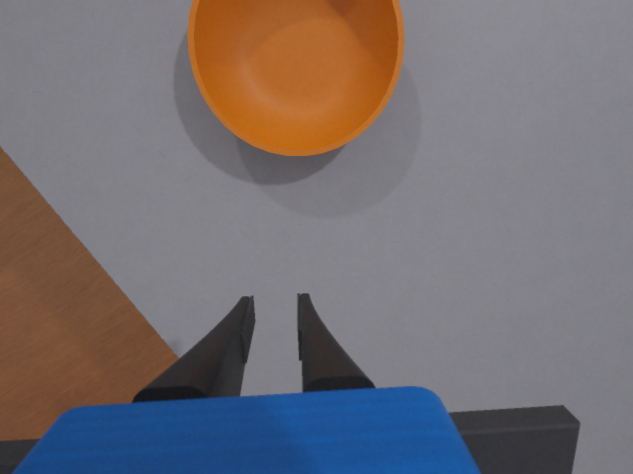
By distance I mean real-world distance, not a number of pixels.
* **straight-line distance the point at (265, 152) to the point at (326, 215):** 5.3 centimeters
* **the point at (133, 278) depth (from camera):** 25.5 centimeters
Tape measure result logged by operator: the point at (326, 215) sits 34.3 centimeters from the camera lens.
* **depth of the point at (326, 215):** 34.3 centimeters
